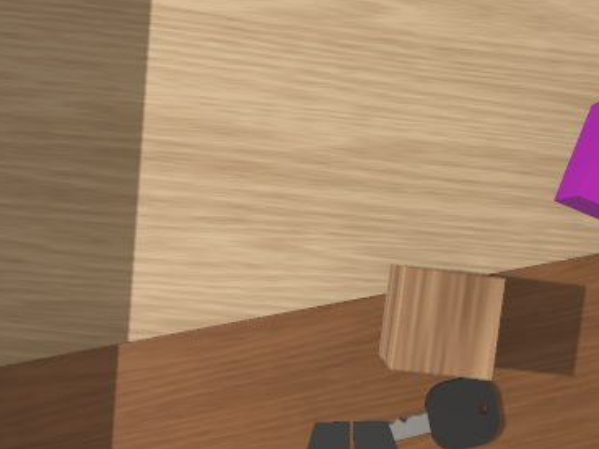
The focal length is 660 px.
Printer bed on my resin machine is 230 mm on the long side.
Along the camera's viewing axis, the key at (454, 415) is 250 mm out.
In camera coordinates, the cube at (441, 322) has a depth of 219 mm.
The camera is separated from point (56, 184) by 259 mm.
